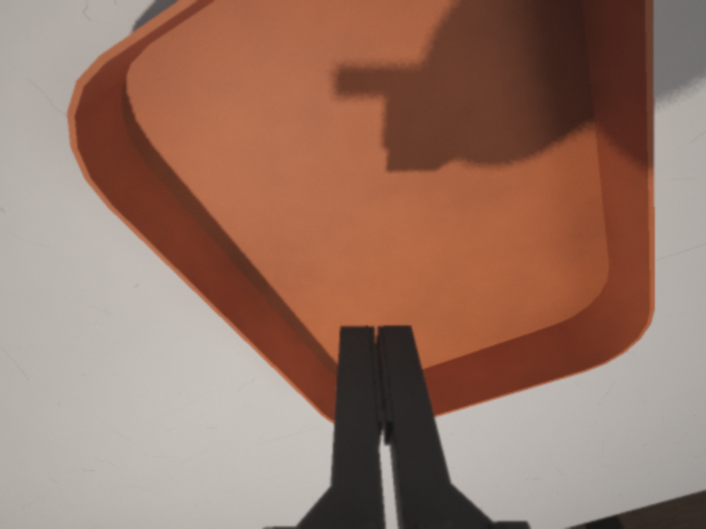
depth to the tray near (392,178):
7 in
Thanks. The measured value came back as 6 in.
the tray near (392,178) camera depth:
6 in
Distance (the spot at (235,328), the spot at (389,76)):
4 in
